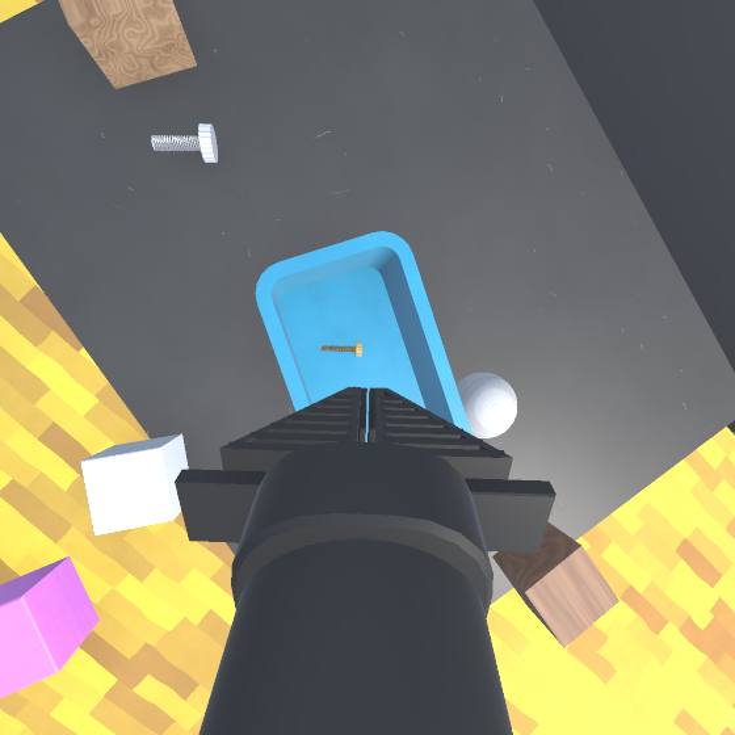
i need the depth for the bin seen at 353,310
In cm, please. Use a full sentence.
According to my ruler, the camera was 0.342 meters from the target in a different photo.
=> The range from the camera to the bin seen at 353,310 is 25.8 centimetres.
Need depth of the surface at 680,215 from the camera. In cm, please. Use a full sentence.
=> The surface at 680,215 is at a depth of 62.2 centimetres.
